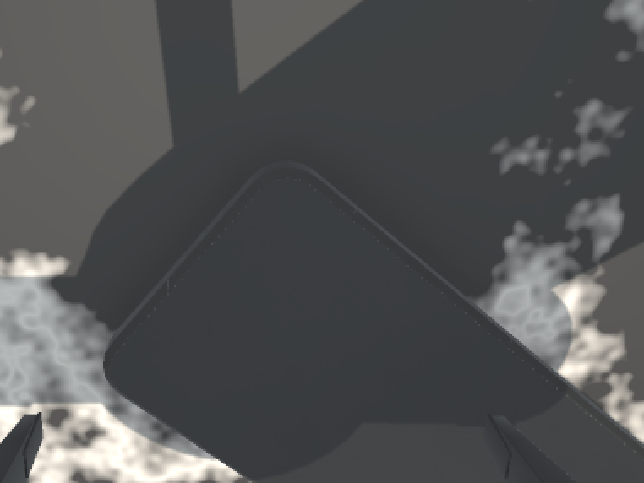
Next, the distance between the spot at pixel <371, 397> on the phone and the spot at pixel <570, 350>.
5.3 centimeters
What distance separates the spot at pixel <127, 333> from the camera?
18.4 centimeters
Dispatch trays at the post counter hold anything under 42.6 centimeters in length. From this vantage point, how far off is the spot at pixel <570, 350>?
20.9 centimeters
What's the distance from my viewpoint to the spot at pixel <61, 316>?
18.9 centimeters
